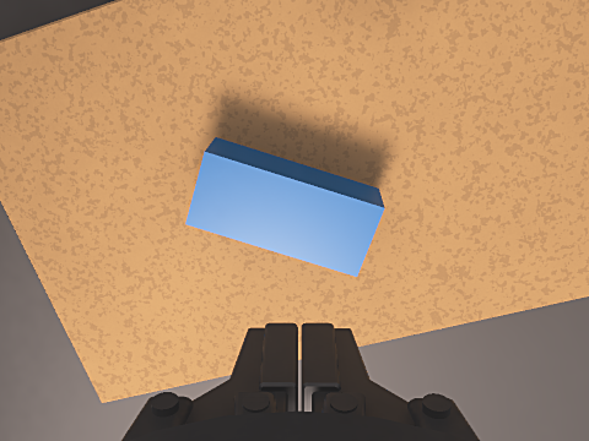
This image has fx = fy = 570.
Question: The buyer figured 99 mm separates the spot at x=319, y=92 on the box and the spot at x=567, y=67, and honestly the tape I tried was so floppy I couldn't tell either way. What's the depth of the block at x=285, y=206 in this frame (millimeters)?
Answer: 196 mm.

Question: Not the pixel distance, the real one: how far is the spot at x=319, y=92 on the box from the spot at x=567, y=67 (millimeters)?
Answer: 84 mm.

